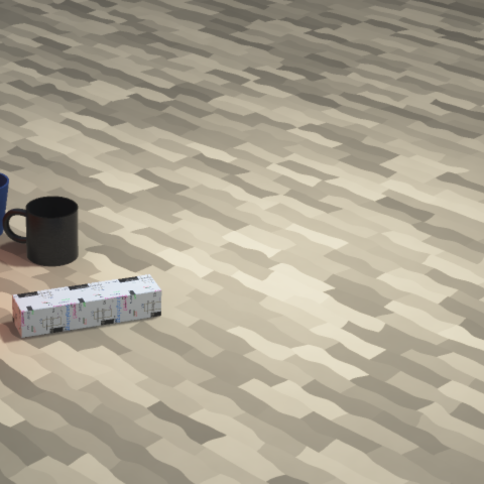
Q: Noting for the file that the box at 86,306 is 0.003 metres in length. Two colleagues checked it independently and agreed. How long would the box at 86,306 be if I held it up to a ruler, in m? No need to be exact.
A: About 0.2 metres, going by the photo. Is 0.003 metres a typo?
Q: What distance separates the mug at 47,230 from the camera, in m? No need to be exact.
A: 2 metres
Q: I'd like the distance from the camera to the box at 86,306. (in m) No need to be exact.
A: 1.8 metres
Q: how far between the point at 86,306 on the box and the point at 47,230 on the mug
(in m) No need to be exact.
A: 0.2 metres
